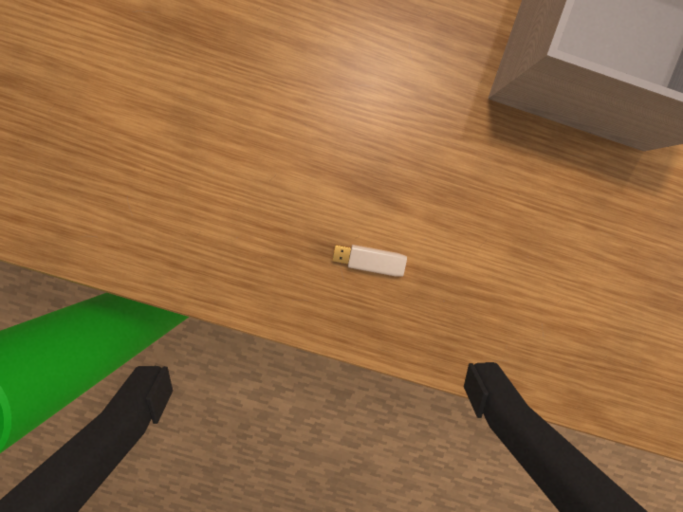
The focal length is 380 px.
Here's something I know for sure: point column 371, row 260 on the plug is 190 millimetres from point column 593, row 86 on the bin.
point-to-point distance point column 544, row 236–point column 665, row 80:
155 millimetres
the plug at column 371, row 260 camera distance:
314 millimetres
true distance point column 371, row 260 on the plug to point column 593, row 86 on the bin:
190 millimetres
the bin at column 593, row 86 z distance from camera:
241 millimetres
